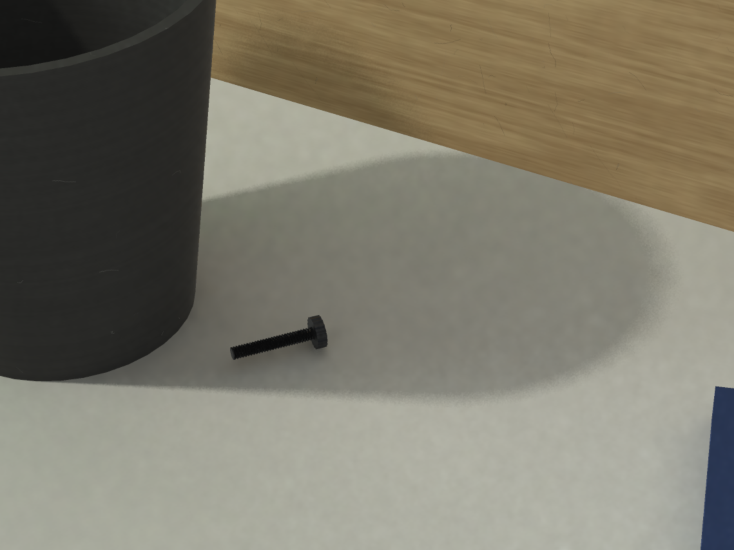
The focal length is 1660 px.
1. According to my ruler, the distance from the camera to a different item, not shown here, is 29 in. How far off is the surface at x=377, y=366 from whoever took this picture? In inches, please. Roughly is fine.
About 14 in
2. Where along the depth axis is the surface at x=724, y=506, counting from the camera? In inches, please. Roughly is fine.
About 12 in
